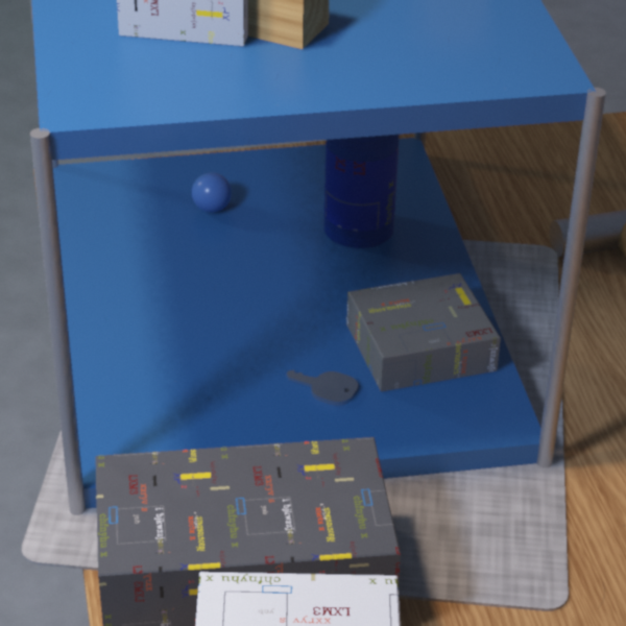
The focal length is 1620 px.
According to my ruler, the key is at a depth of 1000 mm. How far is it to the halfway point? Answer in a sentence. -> That comes to 500 mm.
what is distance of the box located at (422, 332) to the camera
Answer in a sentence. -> Seen from the camera, the box located at (422, 332) lies at a depth of 1003 mm.
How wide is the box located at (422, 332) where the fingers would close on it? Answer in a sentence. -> The width across the box located at (422, 332) works out to 84 mm.
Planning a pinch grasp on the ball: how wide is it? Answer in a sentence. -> In reality, the ball is 27 mm wide.
